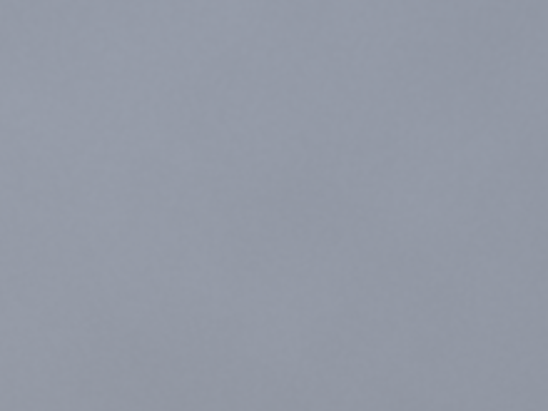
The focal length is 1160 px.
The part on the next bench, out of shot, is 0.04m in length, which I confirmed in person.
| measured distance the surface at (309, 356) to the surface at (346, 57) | 0.03m |
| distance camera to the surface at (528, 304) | 0.13m |
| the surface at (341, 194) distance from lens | 0.12m |
